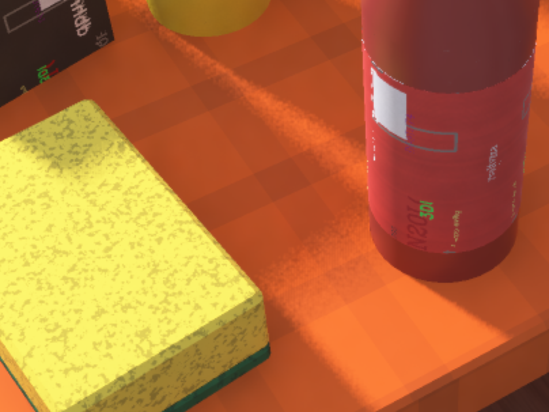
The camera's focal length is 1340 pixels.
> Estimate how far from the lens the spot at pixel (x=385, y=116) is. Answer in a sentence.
Seen from the camera, the spot at pixel (x=385, y=116) lies at a depth of 363 mm.
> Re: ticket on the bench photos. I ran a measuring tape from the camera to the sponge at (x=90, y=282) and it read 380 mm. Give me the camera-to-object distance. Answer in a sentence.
The camera is separated from the sponge at (x=90, y=282) by 380 mm.
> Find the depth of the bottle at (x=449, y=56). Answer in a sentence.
The camera is separated from the bottle at (x=449, y=56) by 334 mm.
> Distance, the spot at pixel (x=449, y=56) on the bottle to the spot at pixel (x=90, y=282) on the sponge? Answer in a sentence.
Going straight from the spot at pixel (x=449, y=56) on the bottle to the spot at pixel (x=90, y=282) on the sponge covers 121 mm.
